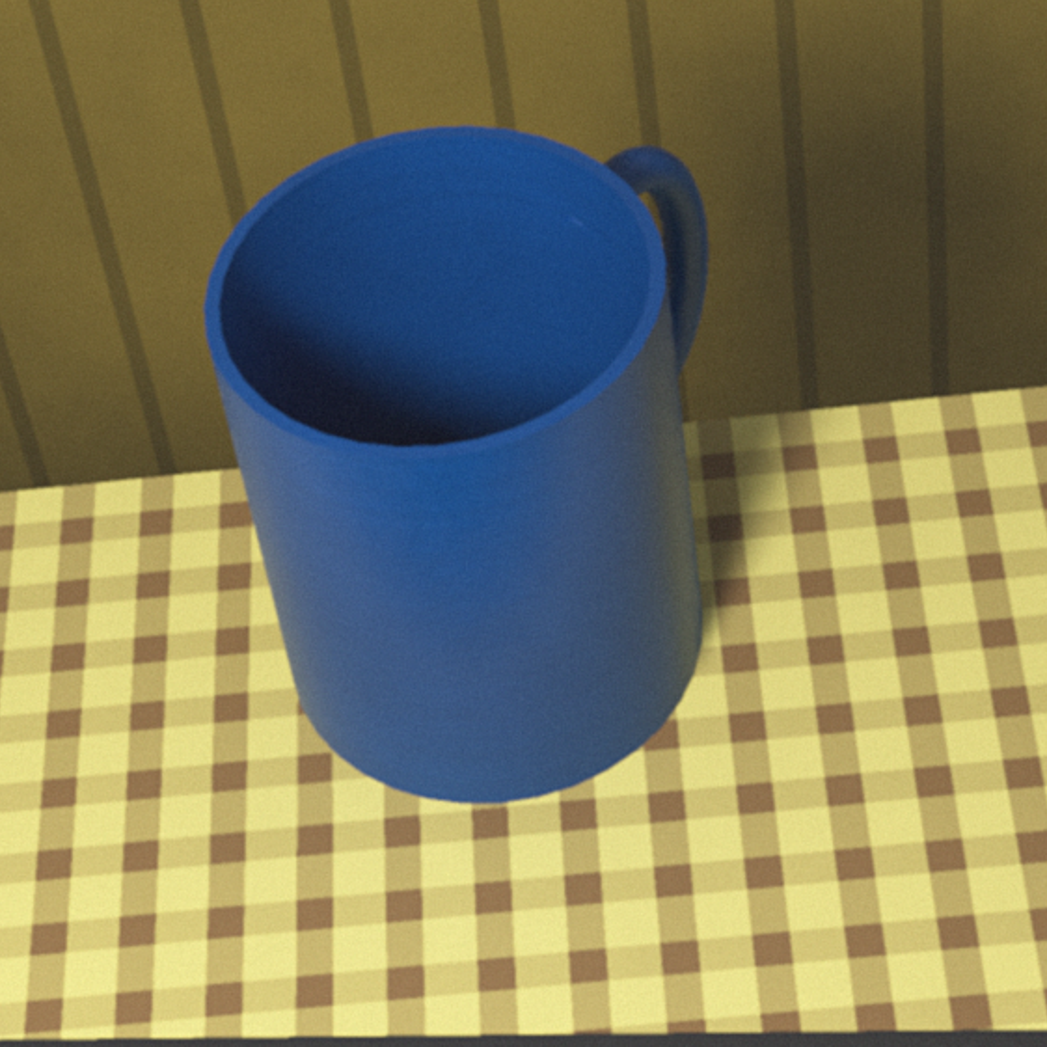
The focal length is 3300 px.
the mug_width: 9 centimetres
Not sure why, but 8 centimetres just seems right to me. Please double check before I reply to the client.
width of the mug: 9 centimetres
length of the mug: 14 centimetres
